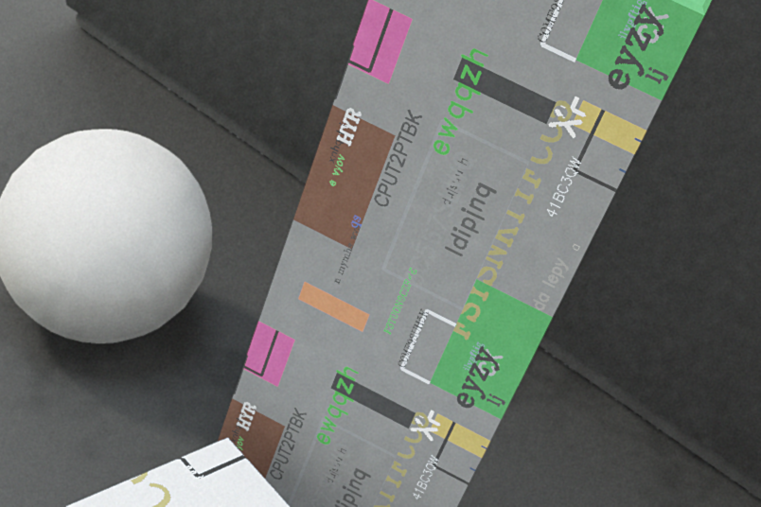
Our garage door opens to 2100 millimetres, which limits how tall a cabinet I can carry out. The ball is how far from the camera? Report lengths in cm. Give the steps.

Physical span ≈ 5.5 cm
Opposite edges: (5, 285), (199, 187)
Span in the image = sqrt((199 - 5)^2 + (285 - 187)^2) = 217 px
Focal length ≈ 1300 px
Depth = focal length * physical span / span in the image = 1300 * 5.5 / 217 = 32.9 cm
